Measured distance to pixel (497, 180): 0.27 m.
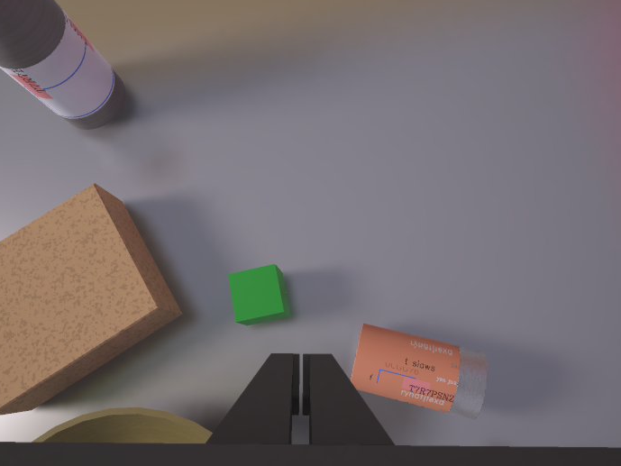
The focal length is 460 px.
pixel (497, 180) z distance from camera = 0.27 m
